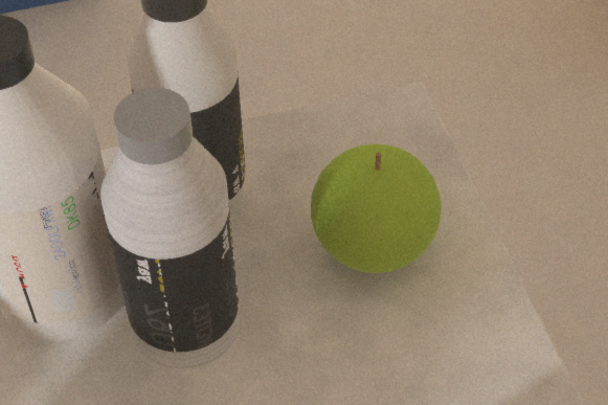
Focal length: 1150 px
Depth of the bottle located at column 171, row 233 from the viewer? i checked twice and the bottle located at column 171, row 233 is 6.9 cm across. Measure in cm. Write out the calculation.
Actual size ~ 6.9 cm (from the question)
Endpoints: (110, 240), (229, 216)
Size in pixels = sqrt((229 - 110)**2 + (240 - 216)**2) = 121 px
Distance from the camera = focal length * actual size / size in pixels = 1150 * 6.9 / 121 = 65.6 cm
